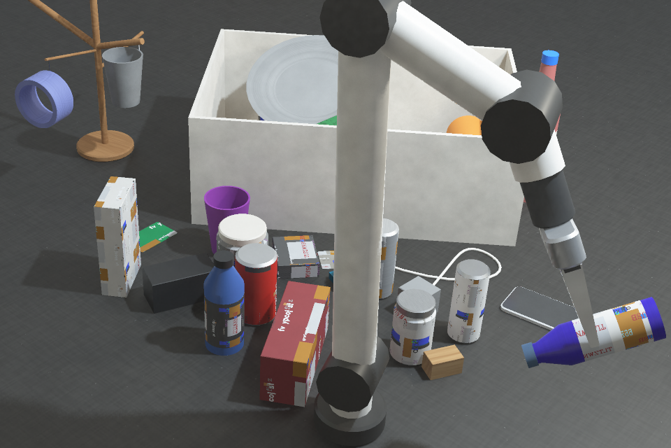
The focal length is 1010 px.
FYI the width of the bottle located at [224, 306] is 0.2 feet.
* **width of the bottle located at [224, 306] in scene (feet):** 0.2
